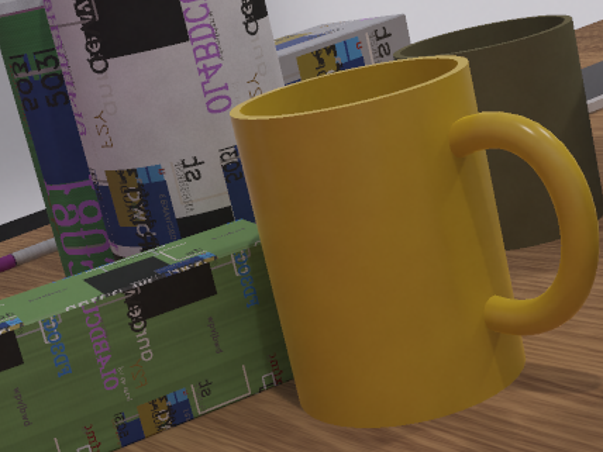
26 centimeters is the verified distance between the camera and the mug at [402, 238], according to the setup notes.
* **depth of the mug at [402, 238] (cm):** 26
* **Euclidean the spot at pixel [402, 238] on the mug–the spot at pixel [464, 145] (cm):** 2.4
